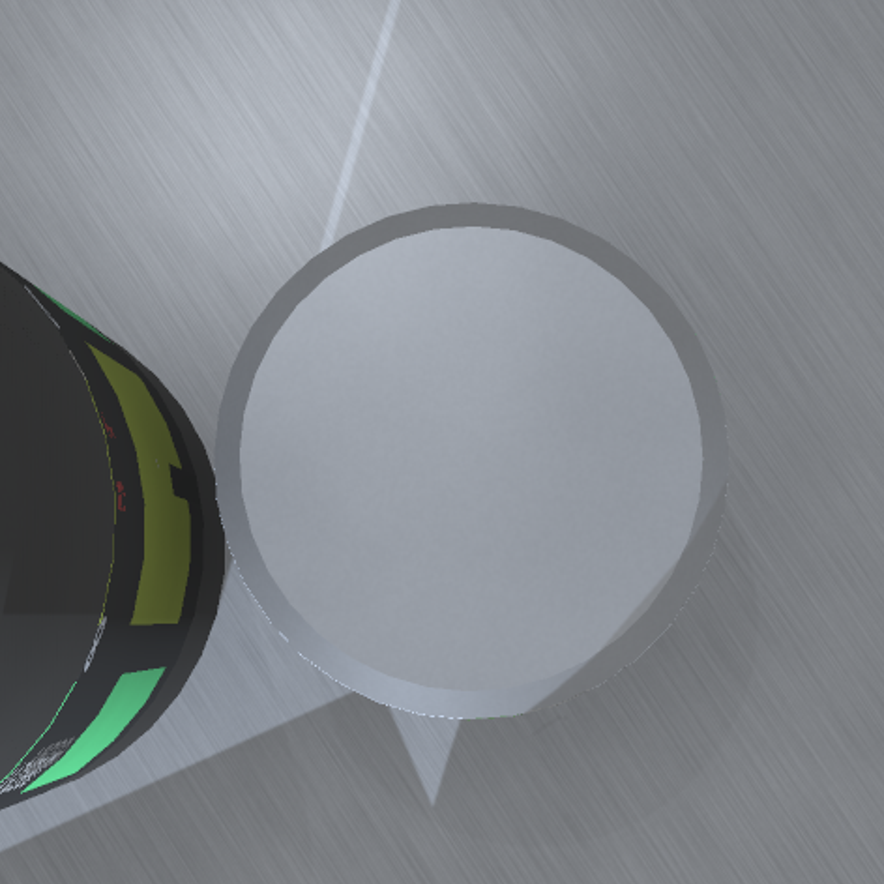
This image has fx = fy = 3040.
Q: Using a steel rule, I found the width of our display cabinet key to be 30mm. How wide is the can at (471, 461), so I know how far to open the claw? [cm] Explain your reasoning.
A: Distance from the camera ≈ 43.4 cm
Endpoints: (289, 279), (653, 644)
Apparent span = √((653 − 289)² + (644 − 279)²) = 515 px
Real span = distance from the camera × apparent span / focal length = 43.4 × 515 / 3040 = 7.4 cm
